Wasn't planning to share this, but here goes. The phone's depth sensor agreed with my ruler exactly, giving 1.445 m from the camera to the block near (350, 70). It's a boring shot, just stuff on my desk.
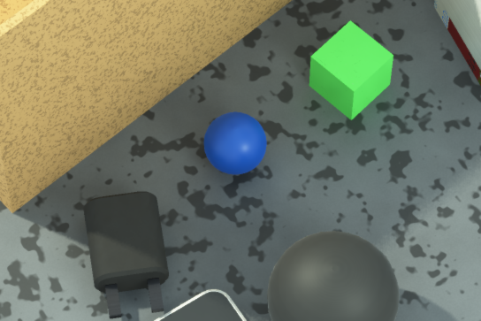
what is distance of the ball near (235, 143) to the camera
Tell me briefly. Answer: Depth: 1.42 m.
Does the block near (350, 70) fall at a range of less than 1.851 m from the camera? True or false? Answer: true
